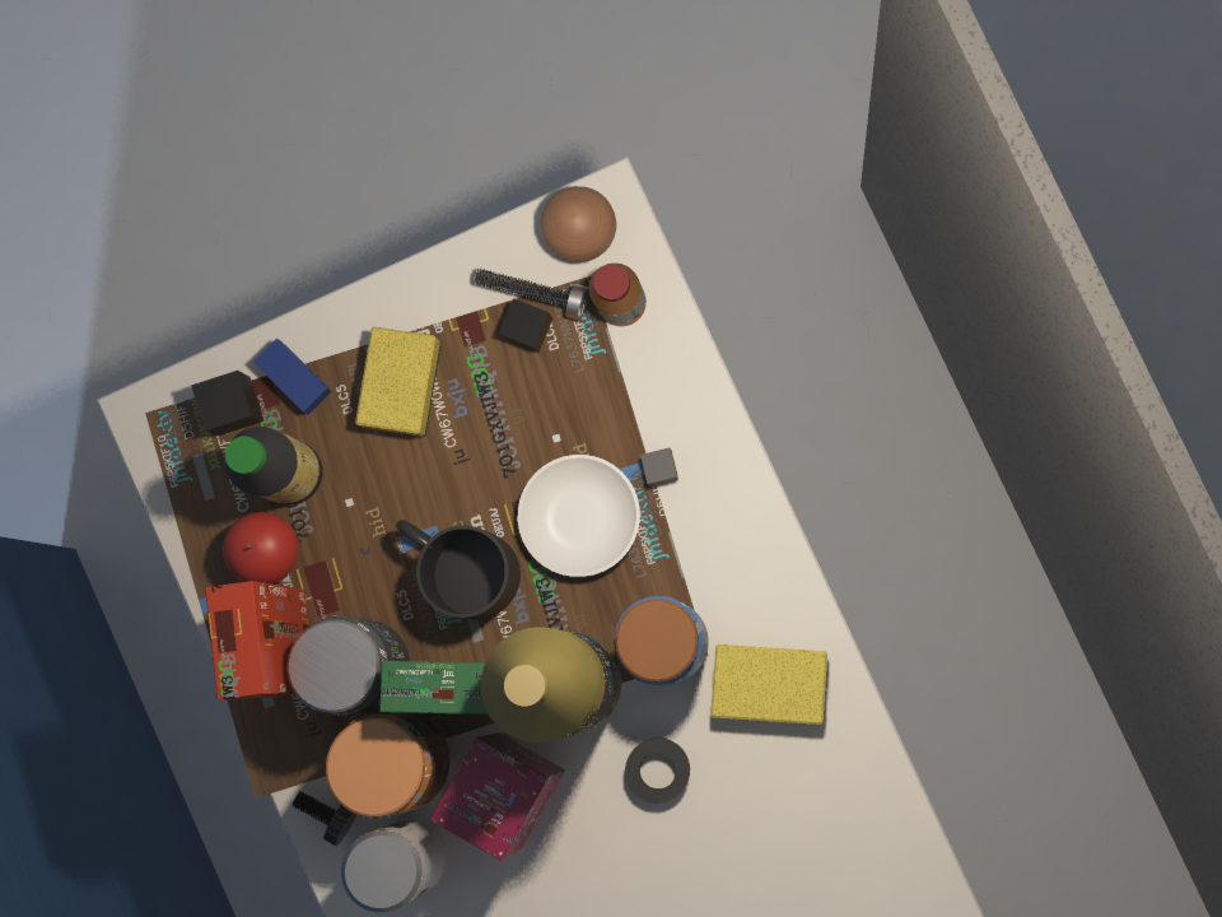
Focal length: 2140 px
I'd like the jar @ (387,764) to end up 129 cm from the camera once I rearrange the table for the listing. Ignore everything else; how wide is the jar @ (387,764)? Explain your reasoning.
Depth ≈ 177.1 cm
Endpoints: (326, 765), (448, 765)
Apparent size = 448 − 326 = 122 px
Real size = depth × apparent size ÷ focal length = 177.1 × 122 ÷ 2140 = 10.1 cm
